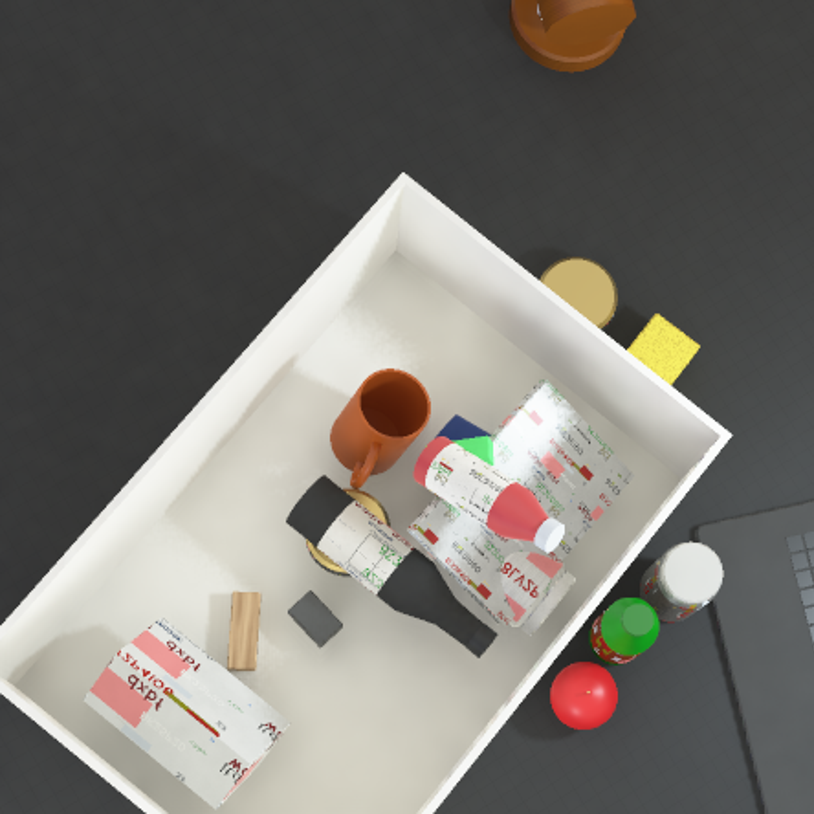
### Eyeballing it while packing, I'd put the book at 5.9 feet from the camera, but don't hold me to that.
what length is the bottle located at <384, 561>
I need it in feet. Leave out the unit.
0.8

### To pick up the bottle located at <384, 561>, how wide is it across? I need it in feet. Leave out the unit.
0.2

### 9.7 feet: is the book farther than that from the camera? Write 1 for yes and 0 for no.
0

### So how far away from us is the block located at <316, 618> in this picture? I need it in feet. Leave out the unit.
6.7

